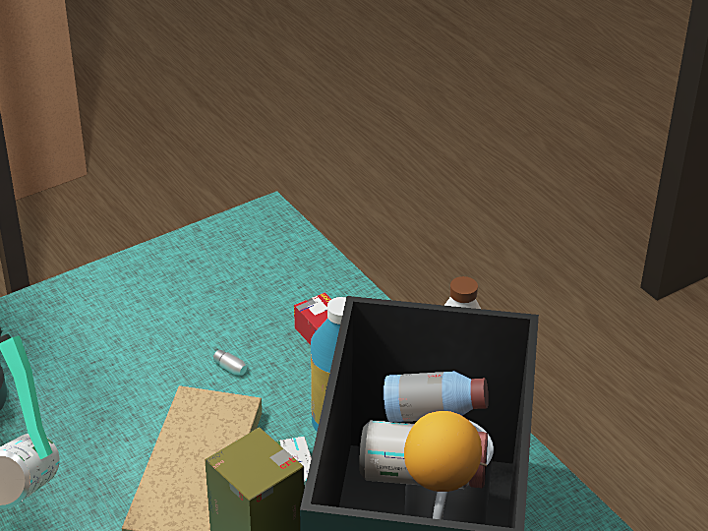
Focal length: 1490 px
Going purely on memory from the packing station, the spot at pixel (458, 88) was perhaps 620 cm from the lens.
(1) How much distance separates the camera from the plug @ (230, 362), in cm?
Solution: Approx. 178 cm.
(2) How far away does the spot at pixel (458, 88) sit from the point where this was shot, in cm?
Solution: Approx. 387 cm.
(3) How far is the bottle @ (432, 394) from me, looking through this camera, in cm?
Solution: Approx. 148 cm.
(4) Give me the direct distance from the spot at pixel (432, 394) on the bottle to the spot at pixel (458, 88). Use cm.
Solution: Approx. 247 cm.
